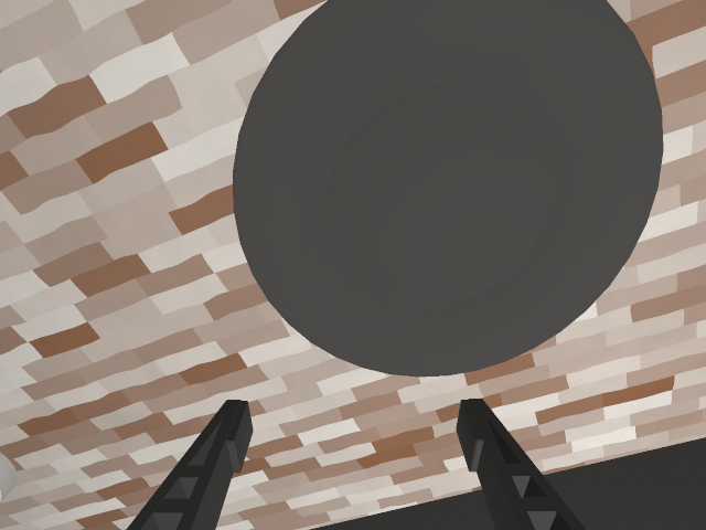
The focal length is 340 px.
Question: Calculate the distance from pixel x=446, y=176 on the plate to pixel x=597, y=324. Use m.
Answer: 0.169

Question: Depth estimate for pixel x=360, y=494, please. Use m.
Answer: 0.345

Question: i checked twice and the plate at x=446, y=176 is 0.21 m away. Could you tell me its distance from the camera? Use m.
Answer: 0.21

